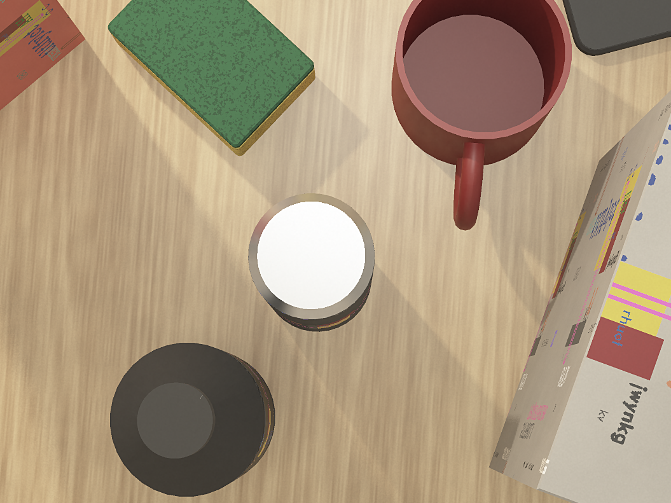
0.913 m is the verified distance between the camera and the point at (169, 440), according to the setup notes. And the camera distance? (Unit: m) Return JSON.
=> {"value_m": 0.913}
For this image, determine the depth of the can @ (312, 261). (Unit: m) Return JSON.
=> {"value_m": 0.96}
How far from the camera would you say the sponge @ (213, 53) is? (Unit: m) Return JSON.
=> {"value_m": 1.103}
